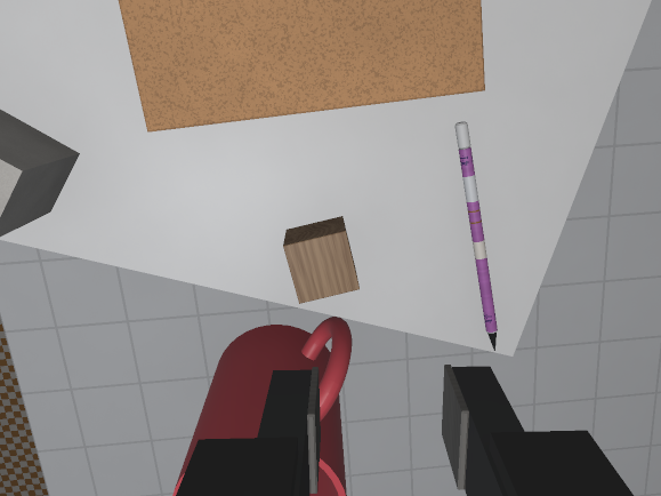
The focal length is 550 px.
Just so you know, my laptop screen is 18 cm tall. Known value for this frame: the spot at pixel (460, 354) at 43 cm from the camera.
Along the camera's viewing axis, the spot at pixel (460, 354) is 43 cm out.
